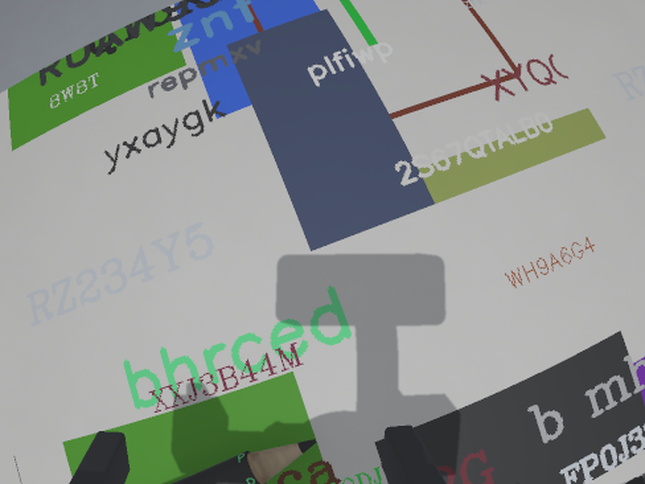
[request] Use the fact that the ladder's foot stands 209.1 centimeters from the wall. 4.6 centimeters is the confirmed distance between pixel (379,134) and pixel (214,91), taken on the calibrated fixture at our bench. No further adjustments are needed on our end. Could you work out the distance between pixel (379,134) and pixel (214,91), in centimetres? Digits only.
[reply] 4.6
